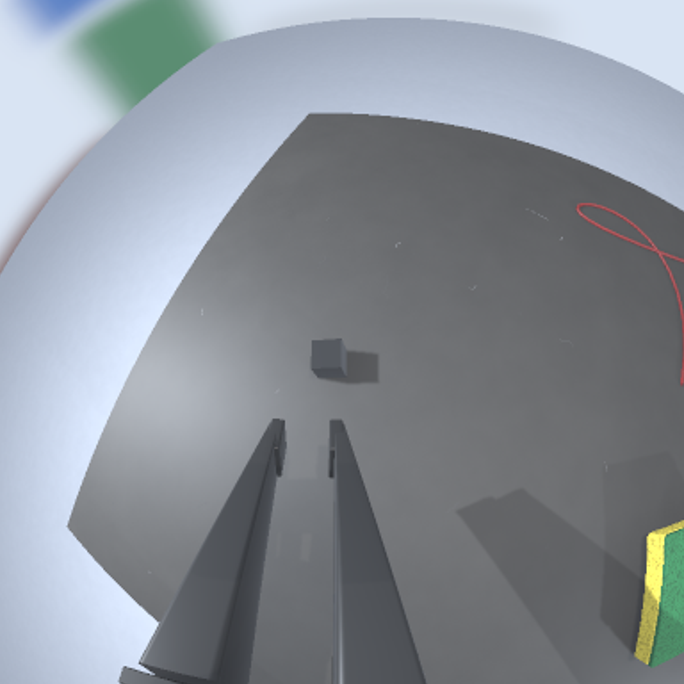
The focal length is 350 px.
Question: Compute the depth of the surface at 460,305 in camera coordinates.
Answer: 27.4 centimetres

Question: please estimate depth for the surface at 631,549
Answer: 16.5 centimetres

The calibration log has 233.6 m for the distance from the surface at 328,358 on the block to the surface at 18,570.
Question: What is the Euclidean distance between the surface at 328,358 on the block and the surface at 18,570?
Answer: 233.6 m can't be right. It looks like about 233.6 centimetres.

